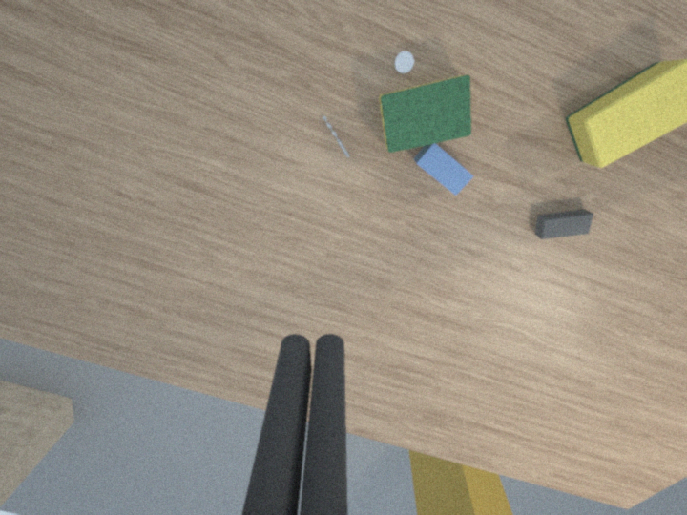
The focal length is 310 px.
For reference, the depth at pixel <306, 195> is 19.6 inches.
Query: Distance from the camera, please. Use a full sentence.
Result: Pixel <306, 195> sits 19.6 inches from the camera.
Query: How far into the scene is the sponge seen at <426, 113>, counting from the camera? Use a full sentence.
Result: In camera coordinates, the sponge seen at <426, 113> has a depth of 15.5 inches.
